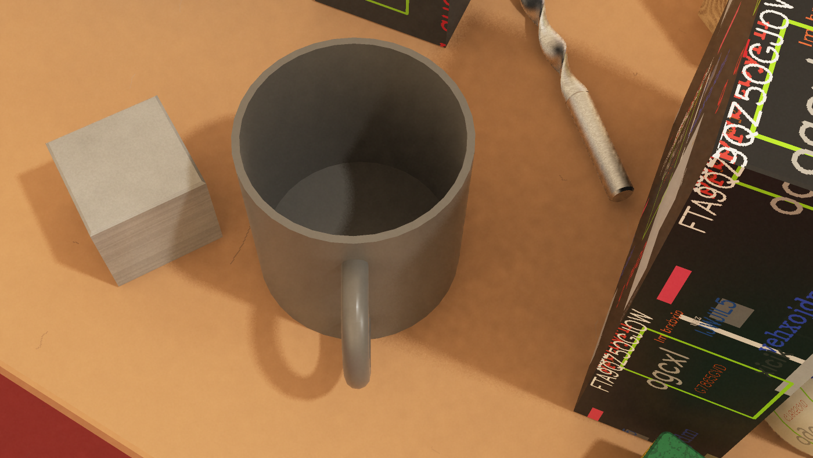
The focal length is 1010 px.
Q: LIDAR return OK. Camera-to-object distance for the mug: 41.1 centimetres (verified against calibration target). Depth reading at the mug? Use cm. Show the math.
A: Depth = 41.1 cm (your figure)
Answer: 41.1 cm
